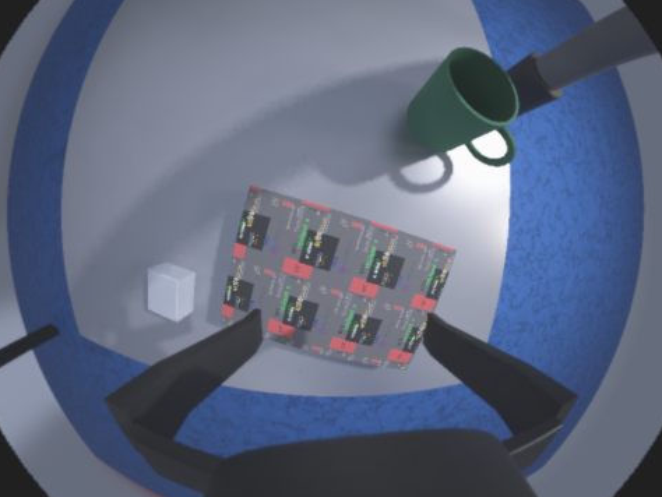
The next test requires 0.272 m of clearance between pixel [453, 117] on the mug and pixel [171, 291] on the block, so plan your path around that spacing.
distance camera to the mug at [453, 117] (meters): 0.152
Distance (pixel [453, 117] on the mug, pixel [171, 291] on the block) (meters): 0.309
